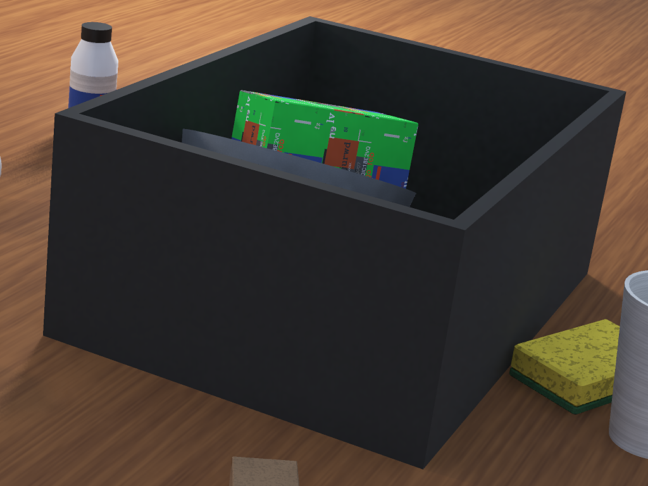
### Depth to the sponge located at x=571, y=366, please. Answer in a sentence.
Its depth is about 1039 millimetres.

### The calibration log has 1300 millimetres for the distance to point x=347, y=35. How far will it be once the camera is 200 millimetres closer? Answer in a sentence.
That comes to 1100 millimetres.

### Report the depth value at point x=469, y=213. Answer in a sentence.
That's 900 millimetres.

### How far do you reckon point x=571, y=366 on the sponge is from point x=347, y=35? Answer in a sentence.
It comes to 409 millimetres.

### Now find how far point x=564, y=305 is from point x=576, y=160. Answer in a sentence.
It comes to 155 millimetres.

